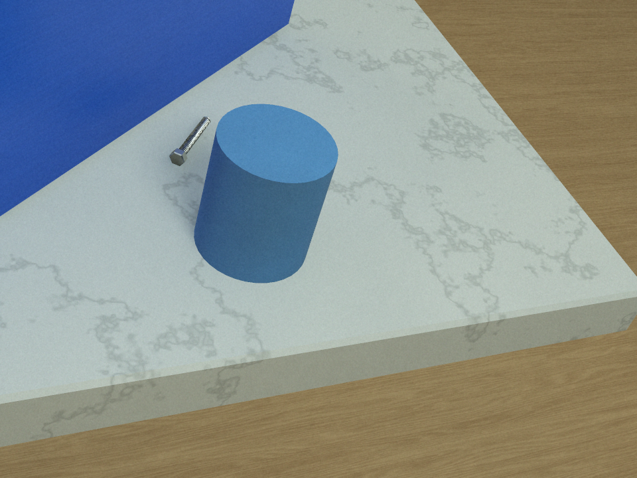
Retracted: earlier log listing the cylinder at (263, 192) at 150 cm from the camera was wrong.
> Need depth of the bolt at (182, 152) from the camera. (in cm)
Approx. 41.5 cm
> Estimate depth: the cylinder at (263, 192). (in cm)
Approx. 34.9 cm
